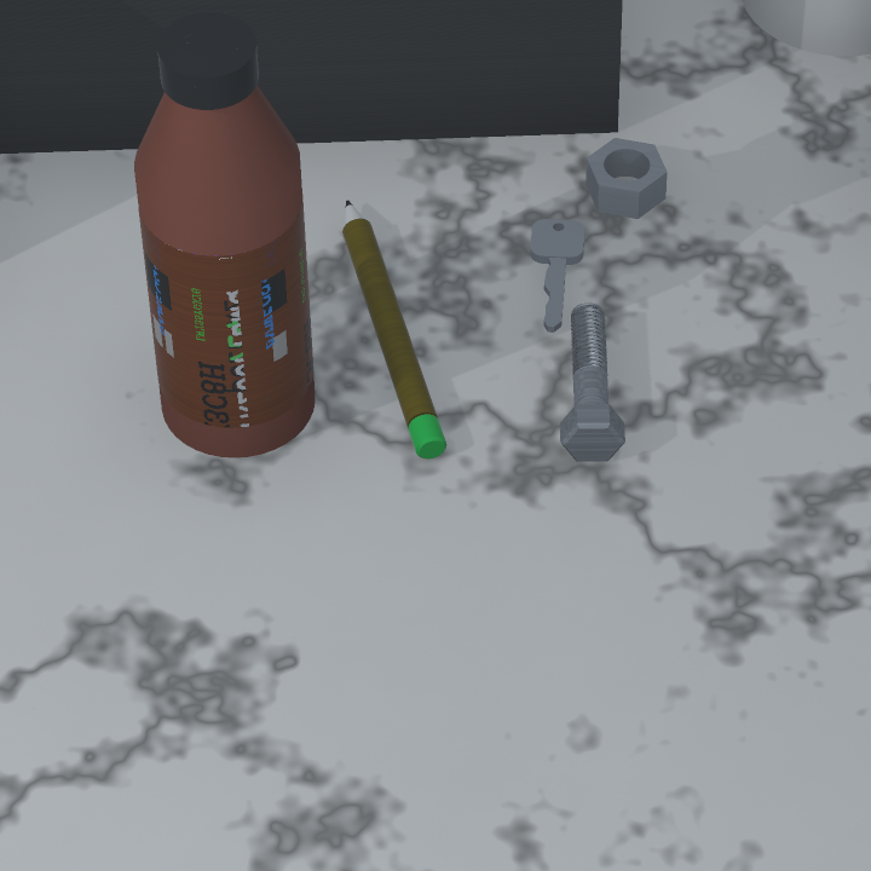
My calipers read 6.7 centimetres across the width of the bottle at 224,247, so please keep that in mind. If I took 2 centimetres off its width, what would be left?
4.7 centimetres
